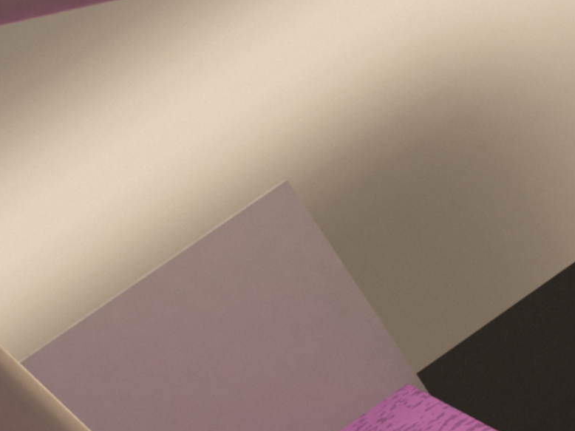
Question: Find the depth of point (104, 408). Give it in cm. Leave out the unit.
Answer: 182.9

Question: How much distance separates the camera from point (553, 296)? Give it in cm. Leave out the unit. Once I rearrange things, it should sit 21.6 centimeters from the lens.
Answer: 563.7

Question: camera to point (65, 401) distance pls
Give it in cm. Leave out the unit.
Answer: 182.3

